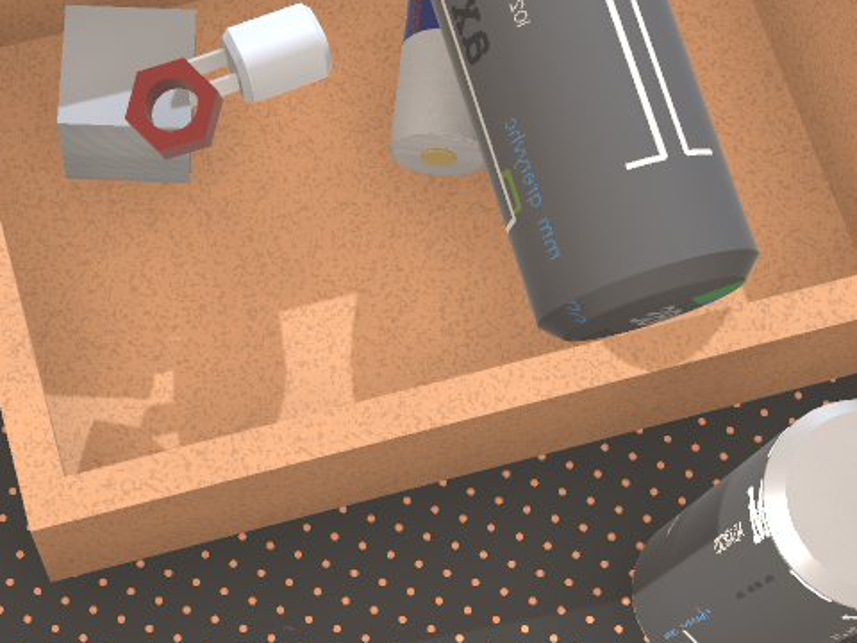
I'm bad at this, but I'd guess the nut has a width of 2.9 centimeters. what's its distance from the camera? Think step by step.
Actual size: about 3.1 cm
Edge pixels: (138, 72), (210, 144)
Size in pixels = sqrt((210 - 138)^2 + (144 - 72)^2) = 102 px
Focal length: about 1680 px
Distance from the camera = focal length * actual size / size in pixels = 1680 * 3.1 / 102 = 51.1 cm
